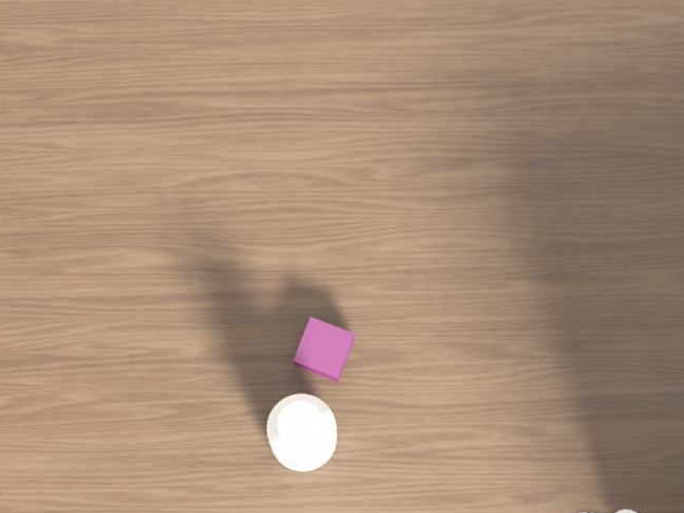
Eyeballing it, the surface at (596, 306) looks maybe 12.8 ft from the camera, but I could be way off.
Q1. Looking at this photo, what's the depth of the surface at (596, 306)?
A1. Roughly 8.2 ft

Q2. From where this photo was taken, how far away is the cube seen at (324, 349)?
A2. Roughly 8.1 ft

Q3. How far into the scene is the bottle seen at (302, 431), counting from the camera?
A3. Roughly 7.8 ft

